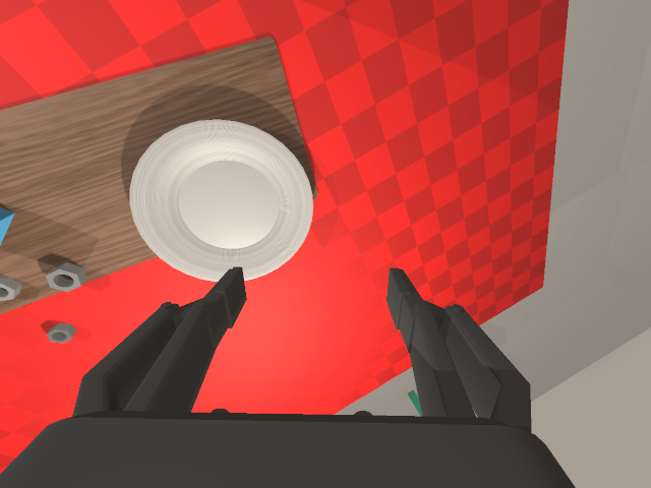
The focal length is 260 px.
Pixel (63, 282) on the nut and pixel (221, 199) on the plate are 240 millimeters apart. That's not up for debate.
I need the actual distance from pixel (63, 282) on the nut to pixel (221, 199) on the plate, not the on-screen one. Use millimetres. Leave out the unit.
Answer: 240
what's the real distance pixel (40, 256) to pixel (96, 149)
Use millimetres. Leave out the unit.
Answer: 168
